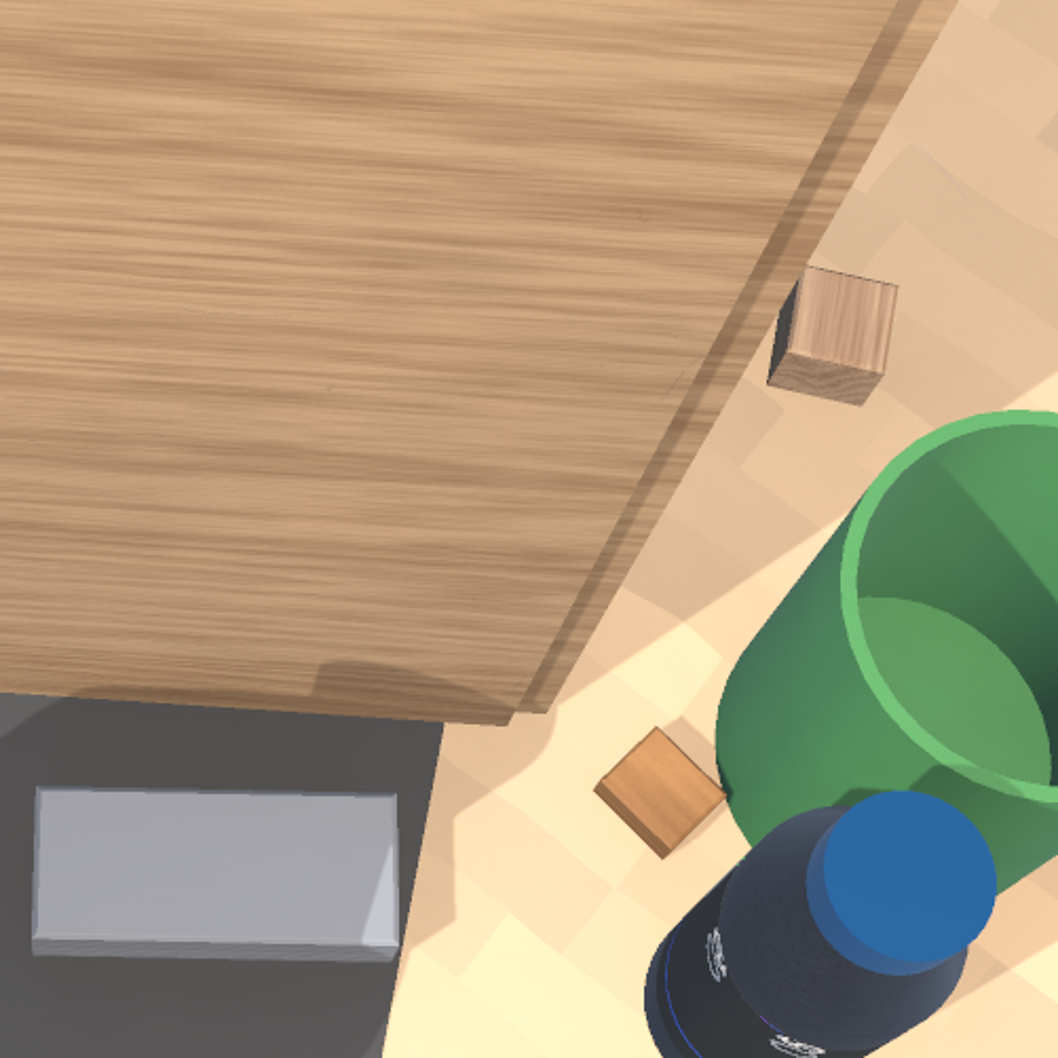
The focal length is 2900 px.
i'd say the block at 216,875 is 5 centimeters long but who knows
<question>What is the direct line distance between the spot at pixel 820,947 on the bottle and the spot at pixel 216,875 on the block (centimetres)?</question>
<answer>14.2</answer>
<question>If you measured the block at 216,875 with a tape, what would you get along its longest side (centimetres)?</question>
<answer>7.7</answer>
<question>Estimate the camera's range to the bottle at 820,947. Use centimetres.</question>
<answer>51.7</answer>
